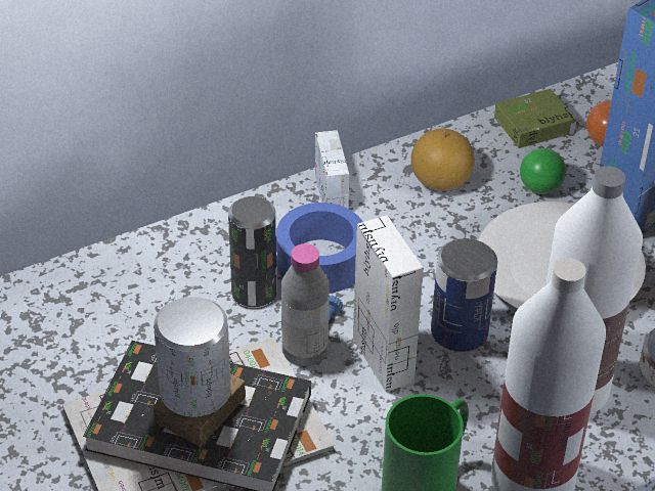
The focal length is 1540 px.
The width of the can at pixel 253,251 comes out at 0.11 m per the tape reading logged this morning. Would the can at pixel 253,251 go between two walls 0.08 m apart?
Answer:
no
